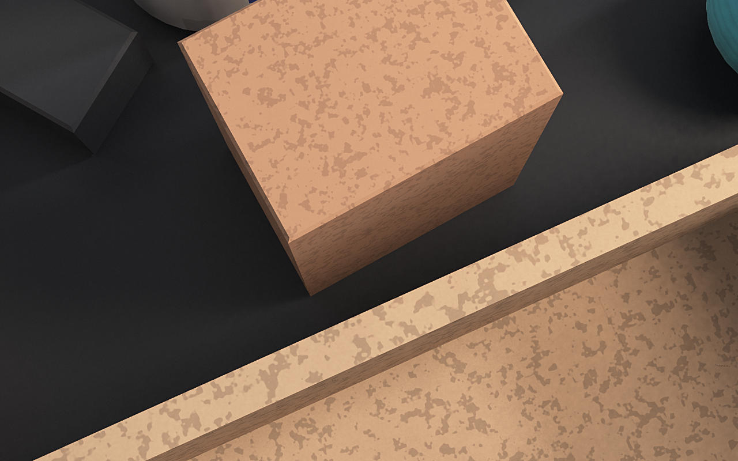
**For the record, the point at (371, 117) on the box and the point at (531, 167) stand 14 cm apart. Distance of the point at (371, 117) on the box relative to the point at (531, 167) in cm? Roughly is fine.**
14 cm.

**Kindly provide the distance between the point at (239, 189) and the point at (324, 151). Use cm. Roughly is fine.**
13 cm.

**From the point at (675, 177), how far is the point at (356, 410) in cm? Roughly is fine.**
16 cm.

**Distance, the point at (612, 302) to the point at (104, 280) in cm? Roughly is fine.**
20 cm.

